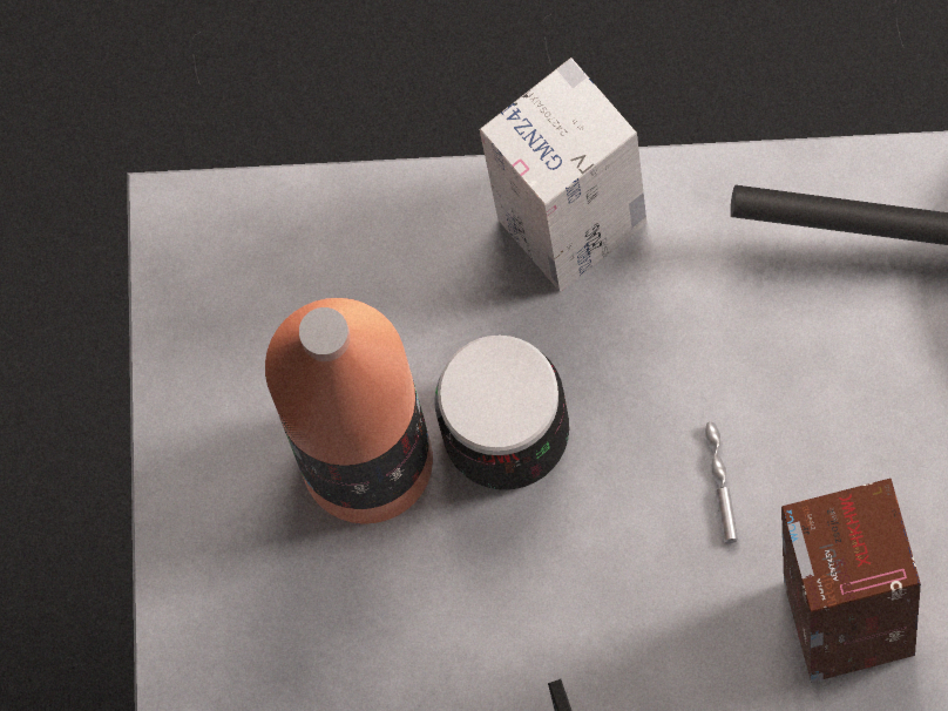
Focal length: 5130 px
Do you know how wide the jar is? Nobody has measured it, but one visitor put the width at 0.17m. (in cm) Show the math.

Distance ~ 332.4 cm
Endpoints: (440, 427), (564, 396)
Span in the image = sqrt((564 - 440)**2 + (427 - 396)**2) = 128 px
Real span = distance * span in the image / focal length = 332.4 * 128 / 5130 = 8.3 cm
